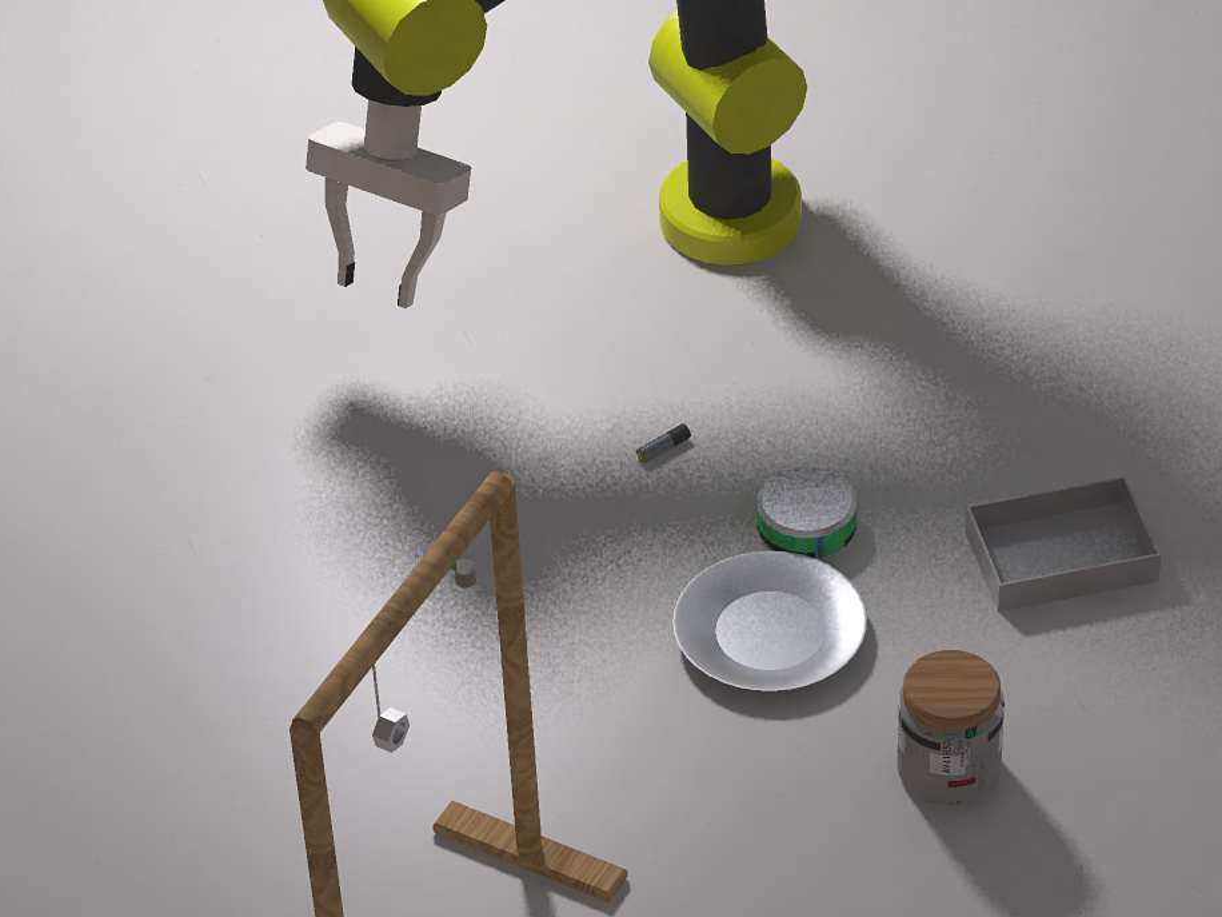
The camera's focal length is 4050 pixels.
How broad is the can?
about 8 centimeters
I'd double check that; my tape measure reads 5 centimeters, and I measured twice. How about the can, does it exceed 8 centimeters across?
no
